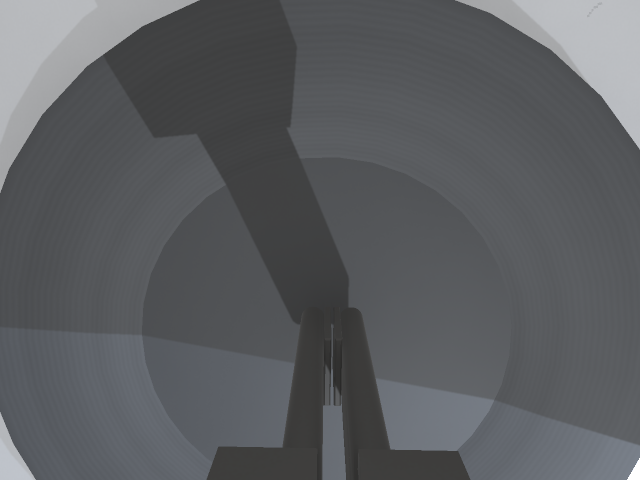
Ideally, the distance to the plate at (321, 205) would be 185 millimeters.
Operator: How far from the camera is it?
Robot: Approx. 159 millimeters.
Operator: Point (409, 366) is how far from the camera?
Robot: Approx. 173 millimeters.
